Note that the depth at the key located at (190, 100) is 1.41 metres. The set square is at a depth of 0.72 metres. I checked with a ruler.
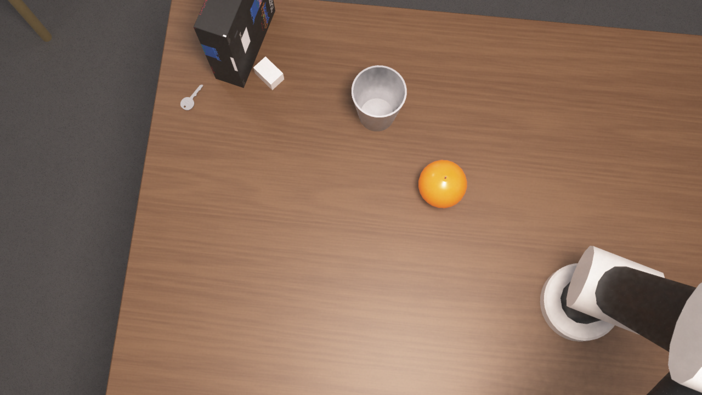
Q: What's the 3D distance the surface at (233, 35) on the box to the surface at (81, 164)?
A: 1.07 metres
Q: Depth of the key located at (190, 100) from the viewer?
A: 1.41 metres
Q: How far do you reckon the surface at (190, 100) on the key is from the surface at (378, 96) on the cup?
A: 0.34 metres
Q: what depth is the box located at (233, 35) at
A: 1.25 metres
